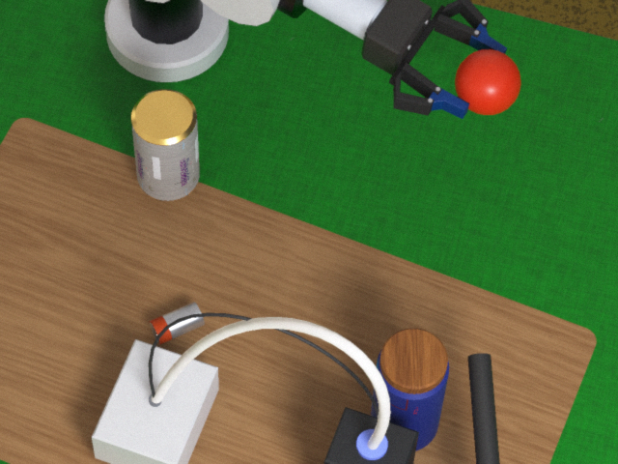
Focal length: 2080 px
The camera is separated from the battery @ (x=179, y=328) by 209 centimeters.
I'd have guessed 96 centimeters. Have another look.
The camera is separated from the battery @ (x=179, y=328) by 209 centimeters.
